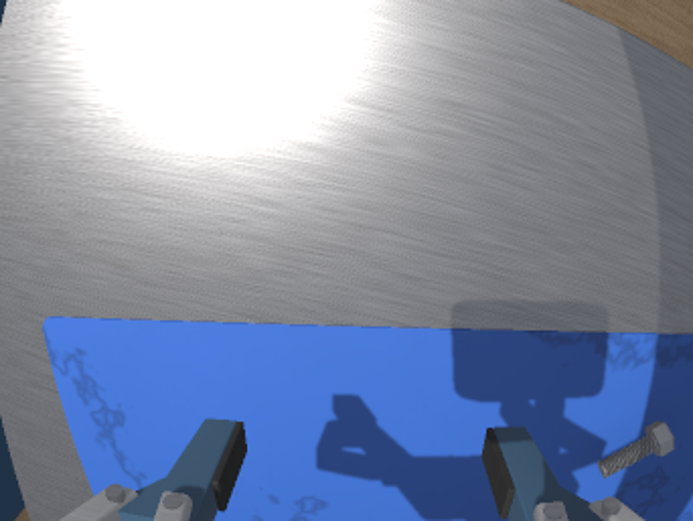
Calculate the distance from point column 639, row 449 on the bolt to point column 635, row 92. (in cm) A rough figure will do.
19 cm

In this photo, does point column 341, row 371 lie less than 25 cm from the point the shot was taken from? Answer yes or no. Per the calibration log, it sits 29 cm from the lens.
No

